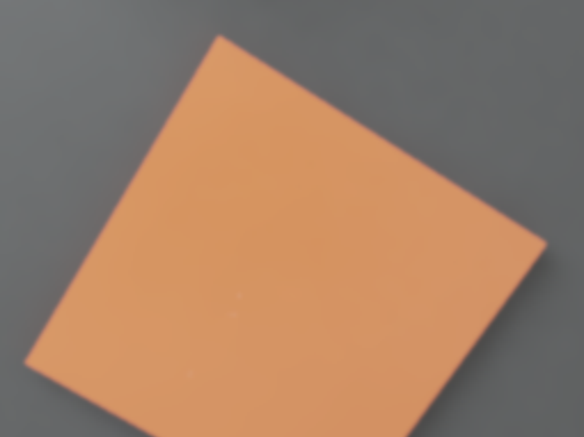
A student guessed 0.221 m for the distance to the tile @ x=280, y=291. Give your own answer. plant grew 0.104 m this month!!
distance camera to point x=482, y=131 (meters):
0.198
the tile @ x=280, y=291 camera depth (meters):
0.195
